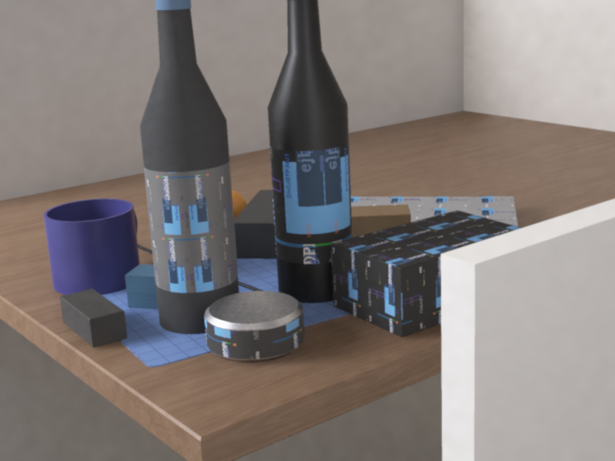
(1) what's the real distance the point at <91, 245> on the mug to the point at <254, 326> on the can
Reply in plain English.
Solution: A string stretched from the point at <91, 245> on the mug to the point at <254, 326> on the can would measure 25.1 cm.
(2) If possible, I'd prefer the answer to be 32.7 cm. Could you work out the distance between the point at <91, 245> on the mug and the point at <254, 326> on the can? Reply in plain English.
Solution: The segment joining the point at <91, 245> on the mug and the point at <254, 326> on the can has a length of 25.1 cm.
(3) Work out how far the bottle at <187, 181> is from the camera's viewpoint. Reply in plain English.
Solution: Seen from the camera, the bottle at <187, 181> lies at a depth of 80.1 cm.
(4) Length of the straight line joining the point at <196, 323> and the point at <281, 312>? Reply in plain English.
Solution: The point at <196, 323> and the point at <281, 312> are 9.4 cm apart.
